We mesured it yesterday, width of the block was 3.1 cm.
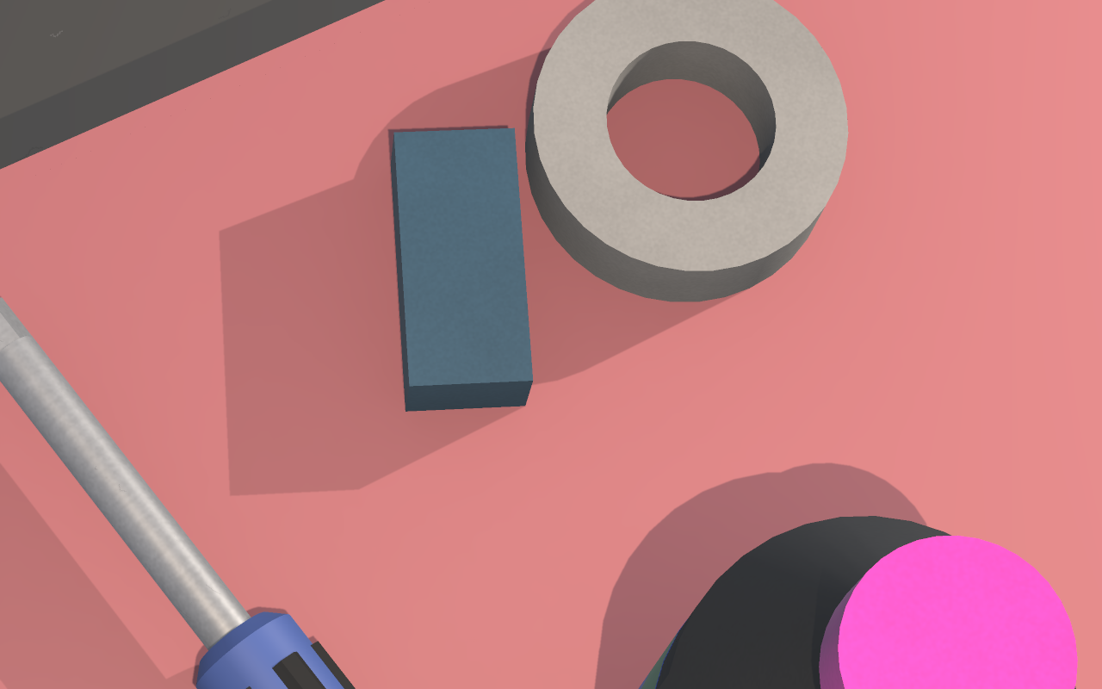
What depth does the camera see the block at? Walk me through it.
Physical size: about 3.1 cm (from the question)
Edge pixels: (397, 272), (525, 265)
Size in the image = sqrt((525 - 397)^2 + (272 - 265)^2) = 128 px
Focal length: about 2830 px
Distance = focal length * physical size / size in the image = 2830 * 3.1 / 128 = 68.5 cm
